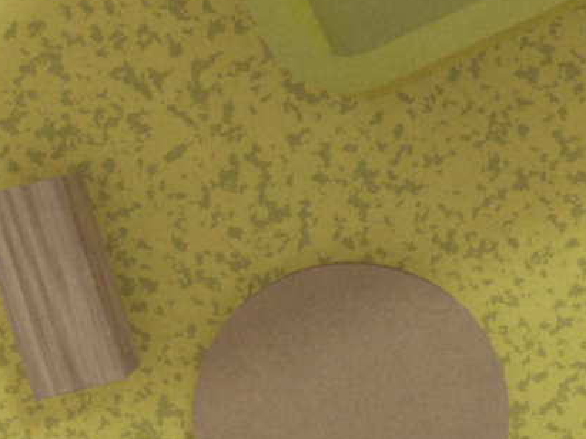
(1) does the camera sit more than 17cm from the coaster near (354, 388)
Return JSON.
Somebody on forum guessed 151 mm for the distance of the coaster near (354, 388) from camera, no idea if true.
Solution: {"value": true}
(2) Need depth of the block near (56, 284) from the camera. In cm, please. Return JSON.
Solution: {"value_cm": 20.1}
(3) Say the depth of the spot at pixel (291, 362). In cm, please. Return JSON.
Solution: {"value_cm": 20.6}
